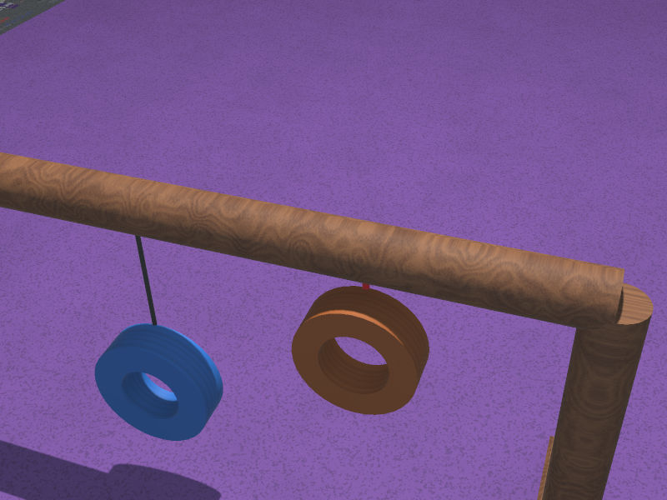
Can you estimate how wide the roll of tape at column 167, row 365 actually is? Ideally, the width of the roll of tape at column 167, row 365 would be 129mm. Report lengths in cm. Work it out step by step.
Depth ~ 40.9 cm
Edges: (109, 346), (209, 416)
Apparent span = sqrt((209 - 109)**2 + (416 - 346)**2) = 122 px
Focal length ~ 840 px
Real span = depth * apparent span / focal length = 40.9 * 122 / 840 = 5.9 cm
